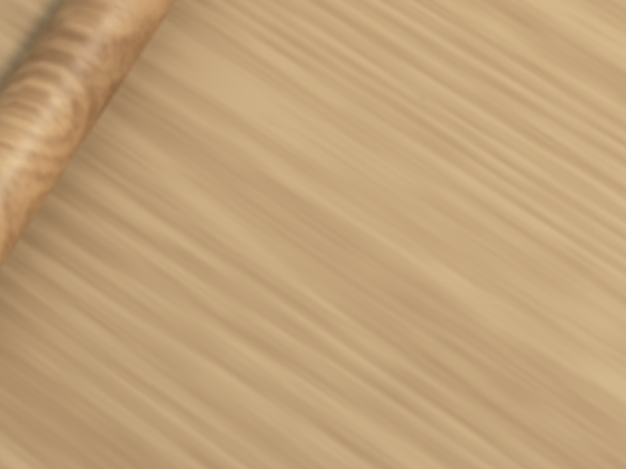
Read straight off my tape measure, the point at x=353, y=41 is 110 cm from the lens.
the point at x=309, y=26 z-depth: 110.3 cm
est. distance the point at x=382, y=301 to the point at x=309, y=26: 10.7 cm
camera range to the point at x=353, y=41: 110 cm
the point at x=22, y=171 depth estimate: 102.2 cm
